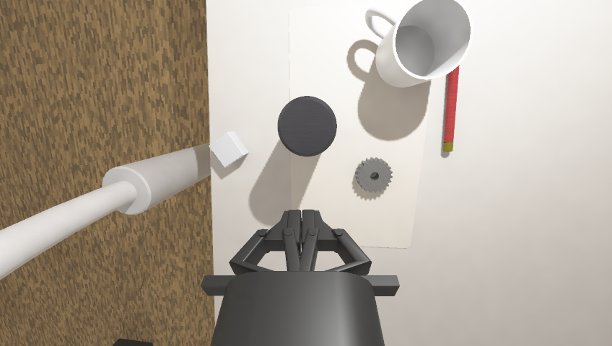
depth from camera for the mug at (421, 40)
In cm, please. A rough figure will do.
about 32 cm

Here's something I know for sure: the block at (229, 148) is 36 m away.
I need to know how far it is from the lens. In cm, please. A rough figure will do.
About 36 cm, going by the photo. Is 36 m a typo?

